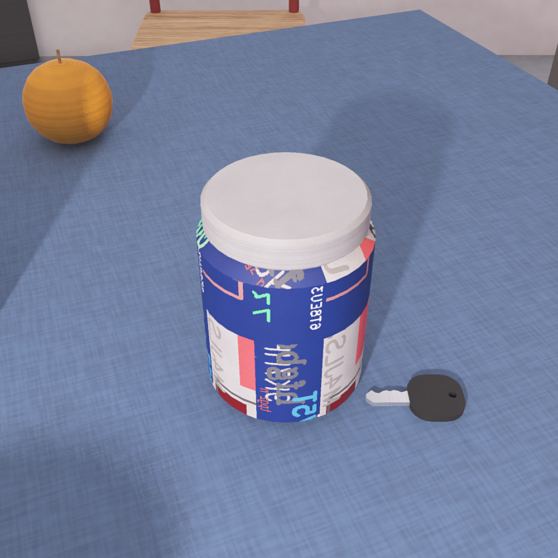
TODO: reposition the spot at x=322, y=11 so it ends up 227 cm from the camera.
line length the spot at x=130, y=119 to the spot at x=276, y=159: 31 cm
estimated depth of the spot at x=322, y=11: 272 cm
